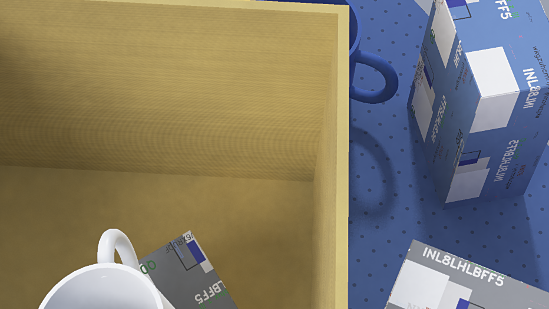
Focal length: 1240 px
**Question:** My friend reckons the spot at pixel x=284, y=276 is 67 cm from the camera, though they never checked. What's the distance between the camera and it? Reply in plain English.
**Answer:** Depth: 92.7 cm.

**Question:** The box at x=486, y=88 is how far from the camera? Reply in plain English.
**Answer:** Around 83.3 cm.

